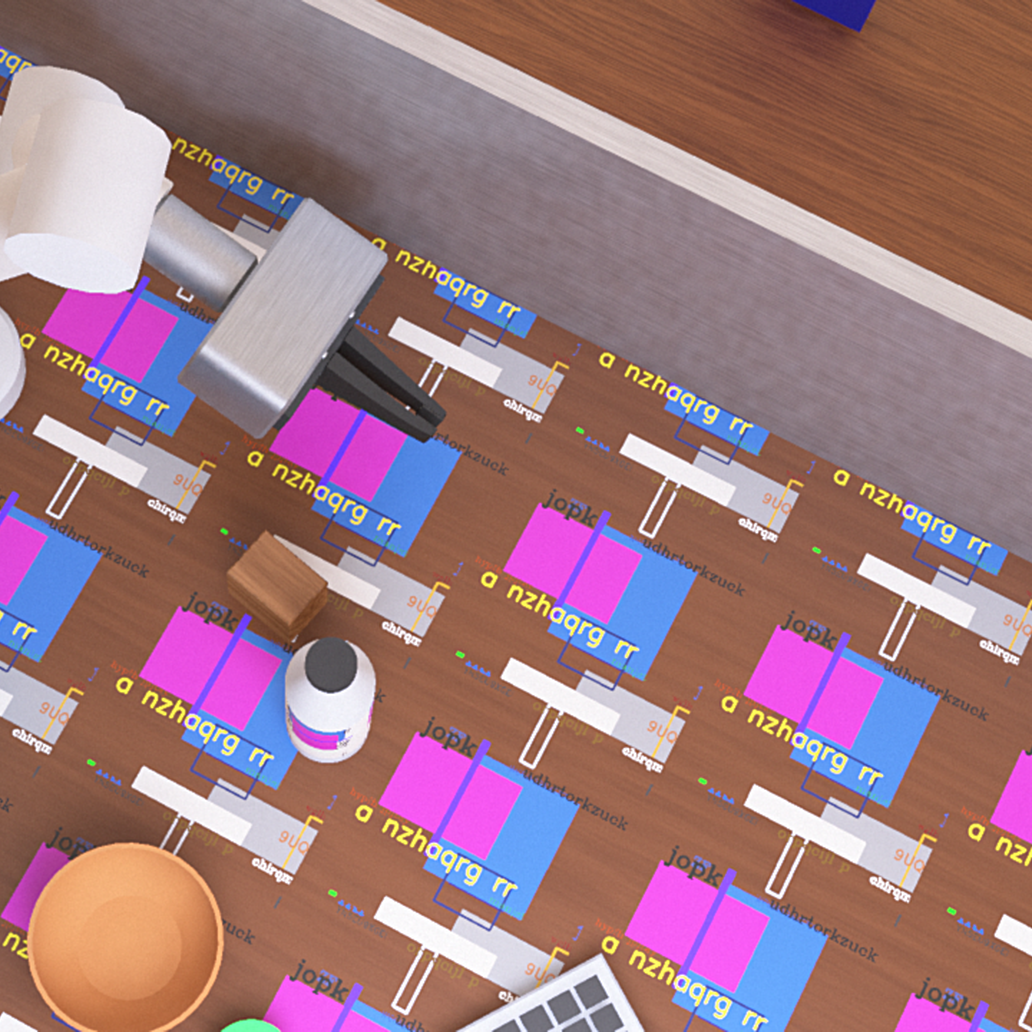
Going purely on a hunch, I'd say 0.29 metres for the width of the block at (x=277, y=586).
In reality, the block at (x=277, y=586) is 0.06 metres wide.
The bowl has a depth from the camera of 1.42 metres.
